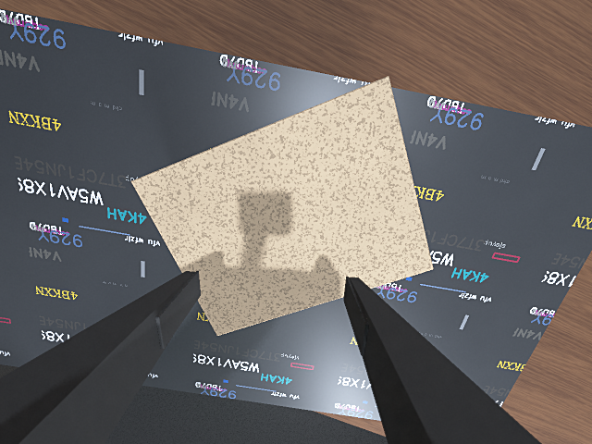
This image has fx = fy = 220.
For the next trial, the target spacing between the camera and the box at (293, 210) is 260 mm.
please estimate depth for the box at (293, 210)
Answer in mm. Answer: Approx. 165 mm
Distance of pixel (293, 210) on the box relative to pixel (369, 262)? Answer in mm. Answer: Approx. 72 mm
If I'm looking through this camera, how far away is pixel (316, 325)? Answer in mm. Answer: Approx. 264 mm
